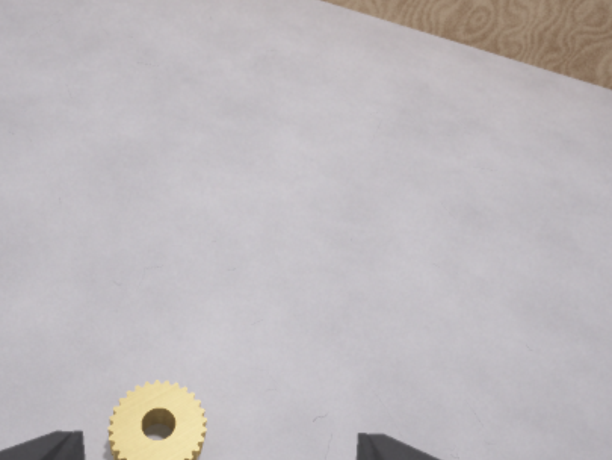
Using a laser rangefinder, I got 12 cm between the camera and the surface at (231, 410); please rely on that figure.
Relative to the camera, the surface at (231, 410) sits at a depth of 12 cm.
